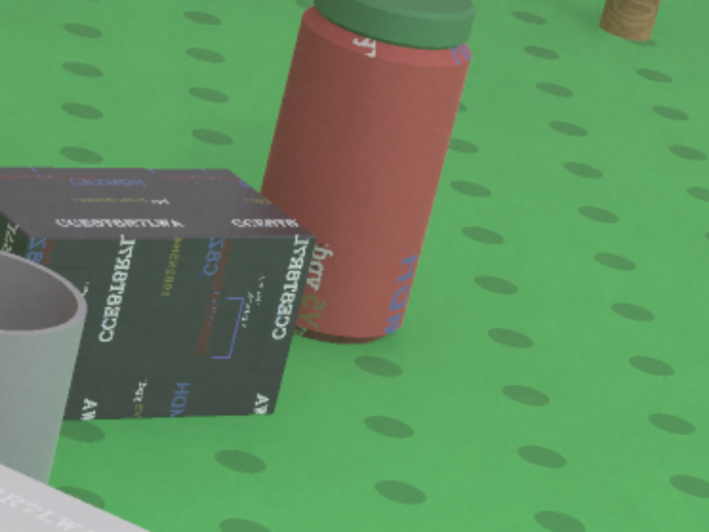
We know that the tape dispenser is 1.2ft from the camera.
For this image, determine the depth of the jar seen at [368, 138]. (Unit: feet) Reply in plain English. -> Close to 4.8ft.
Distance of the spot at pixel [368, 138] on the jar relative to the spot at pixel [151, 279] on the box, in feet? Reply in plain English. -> That's roughly 0.5ft.
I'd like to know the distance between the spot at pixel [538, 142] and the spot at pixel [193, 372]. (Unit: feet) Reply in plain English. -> Just about 1.5ft.
